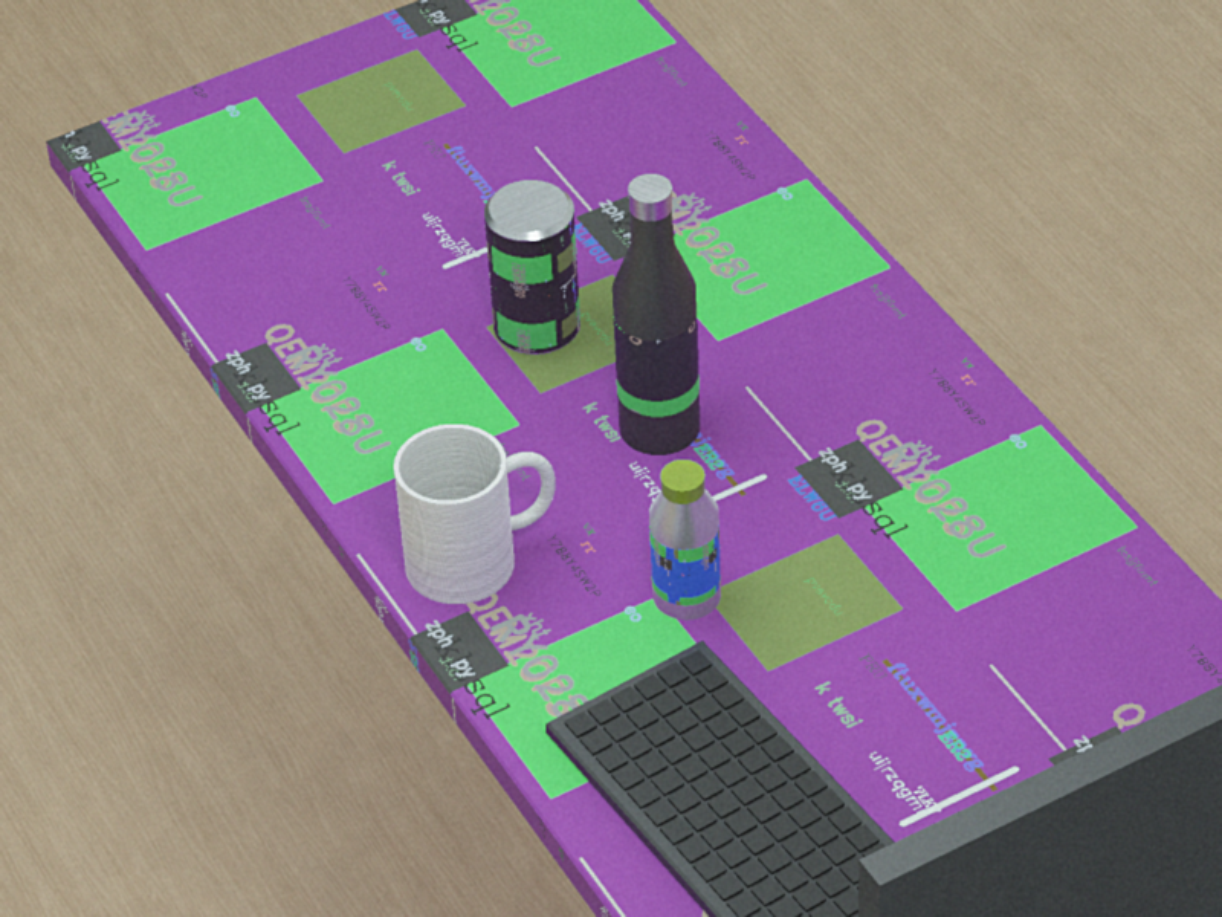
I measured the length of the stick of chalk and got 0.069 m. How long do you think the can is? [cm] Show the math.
Depth ≈ 278.0 cm
Opposite edges: (526, 180), (539, 354)
Apparent size = √((539 − 526)² + (354 − 180)²) = 174 px
Focal length ≈ 3750 px
Actual size = depth × apparent size / focal length = 278.0 × 174 / 3750 = 12.9 cm
